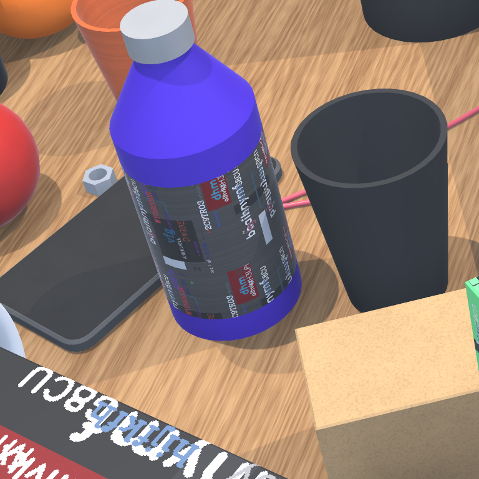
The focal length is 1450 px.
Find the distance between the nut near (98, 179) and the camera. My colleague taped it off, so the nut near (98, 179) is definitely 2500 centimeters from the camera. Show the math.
2500 centimeters can't be right, so I'll go by the picture.
Real size ≈ 1.8 cm
Endpoints: (85, 186), (114, 173)
Apparent size = √((114 - 85)² + (186 - 173)²) = 32 px
Depth = focal length × real size / apparent size = 1450 × 1.8 / 32 = 81.6 cm
